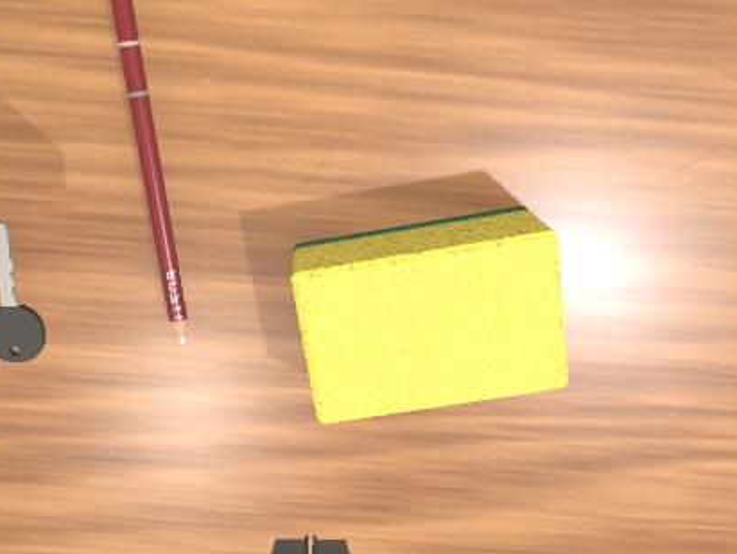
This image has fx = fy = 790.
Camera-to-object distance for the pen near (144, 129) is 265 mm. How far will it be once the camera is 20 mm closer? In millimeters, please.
245 mm.

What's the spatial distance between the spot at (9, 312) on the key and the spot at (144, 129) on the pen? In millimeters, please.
88 mm.

